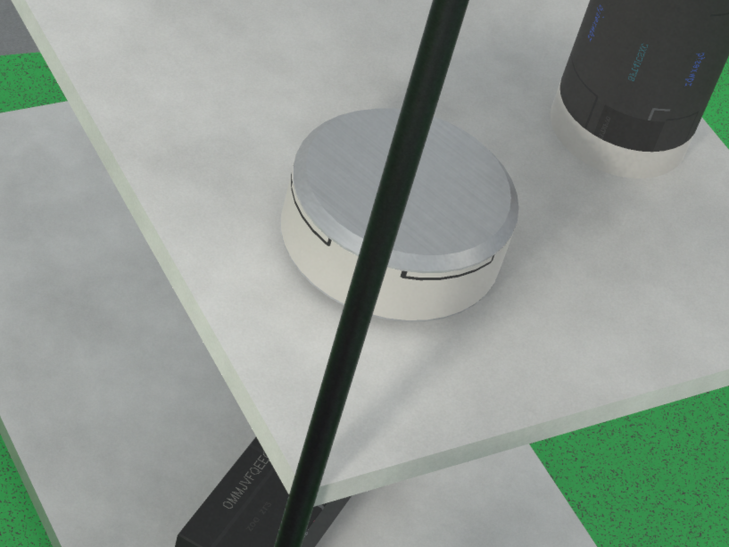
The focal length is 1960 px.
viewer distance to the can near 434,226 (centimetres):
70.4
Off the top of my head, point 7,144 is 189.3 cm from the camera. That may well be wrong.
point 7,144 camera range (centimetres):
109.3
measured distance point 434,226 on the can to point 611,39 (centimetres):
11.6
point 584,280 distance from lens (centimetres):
75.2
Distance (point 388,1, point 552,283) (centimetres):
16.9
